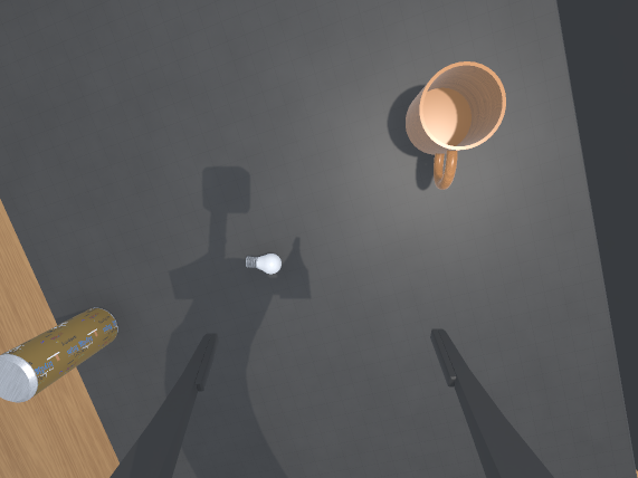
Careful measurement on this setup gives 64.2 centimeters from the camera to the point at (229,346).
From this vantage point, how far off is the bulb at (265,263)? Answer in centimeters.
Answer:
57.4
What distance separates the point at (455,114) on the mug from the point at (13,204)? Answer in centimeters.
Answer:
75.6
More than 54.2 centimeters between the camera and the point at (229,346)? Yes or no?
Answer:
Yes.
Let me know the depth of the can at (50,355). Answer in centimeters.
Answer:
50.9
